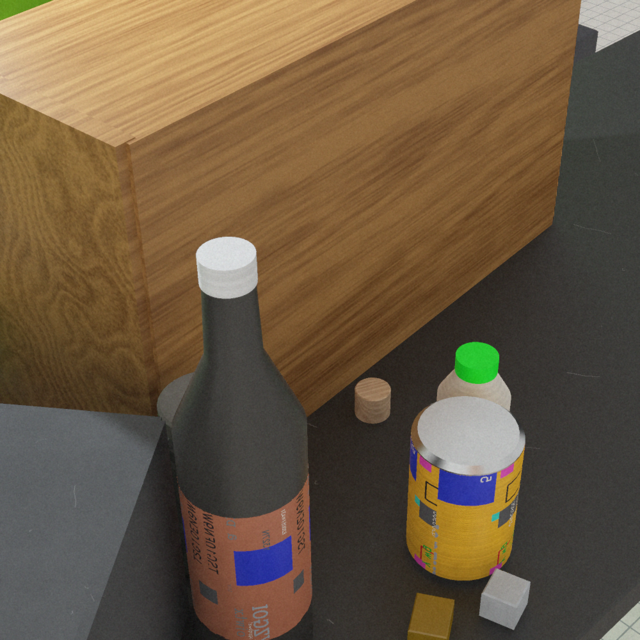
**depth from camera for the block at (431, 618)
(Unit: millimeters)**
Seen from the camera, the block at (431, 618) lies at a depth of 741 millimeters.

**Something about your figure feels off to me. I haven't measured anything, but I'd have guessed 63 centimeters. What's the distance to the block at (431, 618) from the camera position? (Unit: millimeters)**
The block at (431, 618) has a depth from the camera of 741 millimeters.

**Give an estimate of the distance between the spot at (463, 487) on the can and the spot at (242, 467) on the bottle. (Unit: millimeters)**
A straight line from the spot at (463, 487) on the can to the spot at (242, 467) on the bottle would be 177 millimeters long.

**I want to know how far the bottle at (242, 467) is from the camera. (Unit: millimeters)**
The depth of the bottle at (242, 467) is 617 millimeters.

